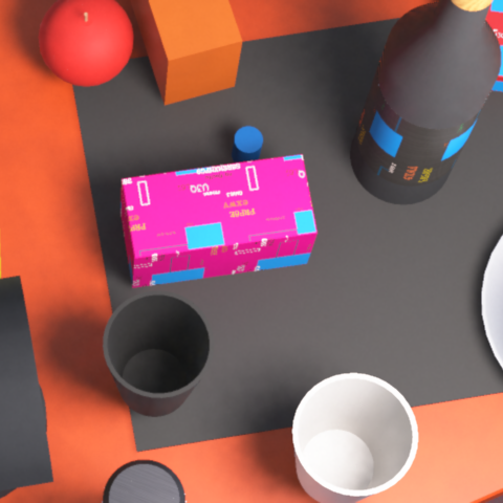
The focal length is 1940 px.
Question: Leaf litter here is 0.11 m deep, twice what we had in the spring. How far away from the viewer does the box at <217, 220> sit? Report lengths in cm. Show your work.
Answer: Physical span ≈ 13.2 cm
Edge pixels: (124, 233), (311, 207)
Span in pixels = sqrt((311 - 124)^2 + (233 - 207)^2) = 189 px
Depth = focal length * physical span / span in pixels = 1940 * 13.2 / 189 = 135.5 cm
